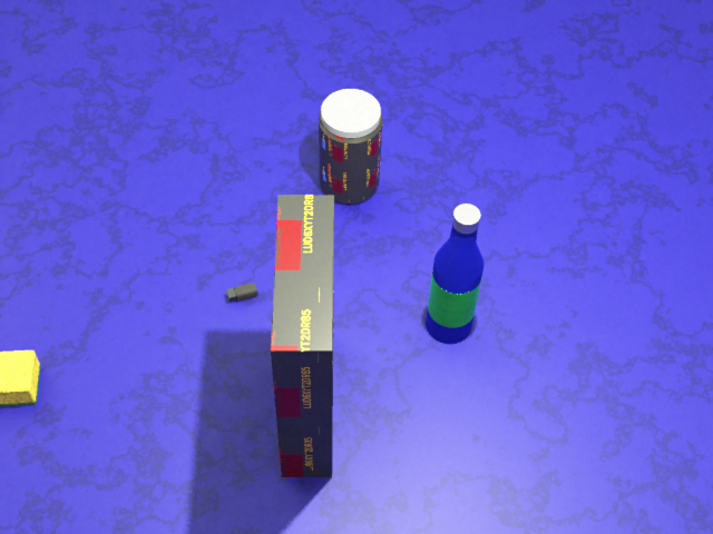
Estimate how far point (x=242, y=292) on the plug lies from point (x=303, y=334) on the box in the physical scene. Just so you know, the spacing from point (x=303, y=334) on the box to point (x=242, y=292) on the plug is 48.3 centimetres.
48.3 centimetres
